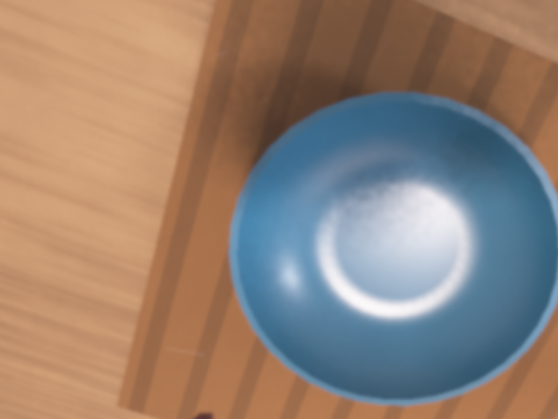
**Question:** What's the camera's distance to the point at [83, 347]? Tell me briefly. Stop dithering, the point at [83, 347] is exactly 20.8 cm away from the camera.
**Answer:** The camera depth at the point at [83, 347] is 20.8 cm.

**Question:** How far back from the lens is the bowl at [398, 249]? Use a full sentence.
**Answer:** The distance from the camera to the bowl at [398, 249] is 16.5 cm.

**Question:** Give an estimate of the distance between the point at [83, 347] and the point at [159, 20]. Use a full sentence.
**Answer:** The 3D distance between the point at [83, 347] and the point at [159, 20] comes to 12.3 cm.

